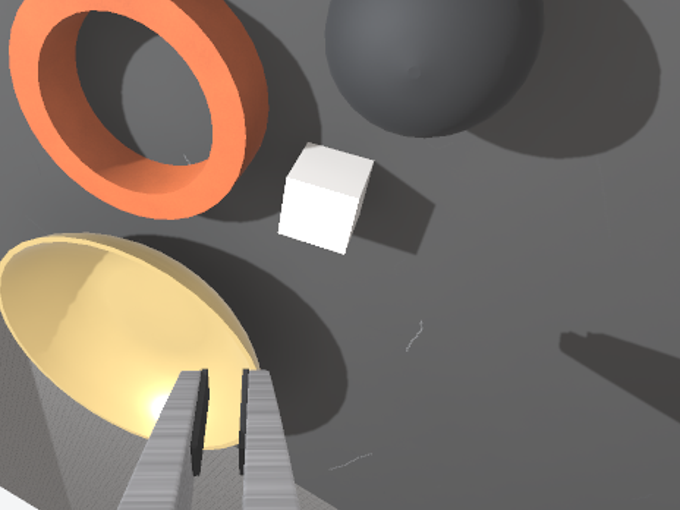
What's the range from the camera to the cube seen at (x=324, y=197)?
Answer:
0.192 meters.
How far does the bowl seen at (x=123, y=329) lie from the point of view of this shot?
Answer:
0.321 meters.
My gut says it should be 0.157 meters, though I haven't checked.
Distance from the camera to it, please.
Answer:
0.321 meters.
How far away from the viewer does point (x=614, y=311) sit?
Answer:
0.228 meters.
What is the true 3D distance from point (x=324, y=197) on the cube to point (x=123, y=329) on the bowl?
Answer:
0.194 meters.
